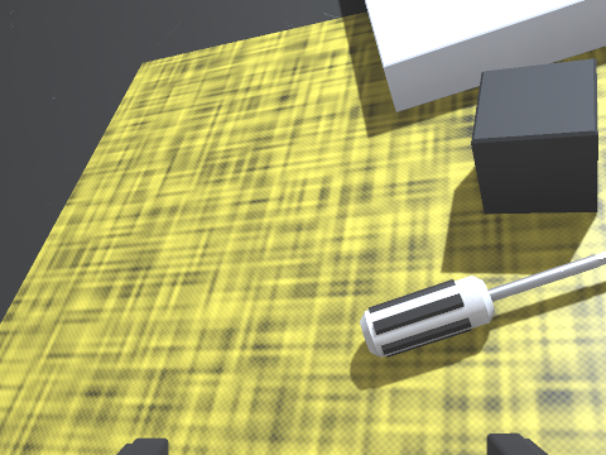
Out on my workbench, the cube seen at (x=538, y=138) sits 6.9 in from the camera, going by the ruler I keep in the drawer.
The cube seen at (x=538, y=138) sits 6.9 in from the camera.
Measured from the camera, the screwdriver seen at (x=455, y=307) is 6.7 in away.
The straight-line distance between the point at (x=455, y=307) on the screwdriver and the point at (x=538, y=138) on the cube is 2.1 in.
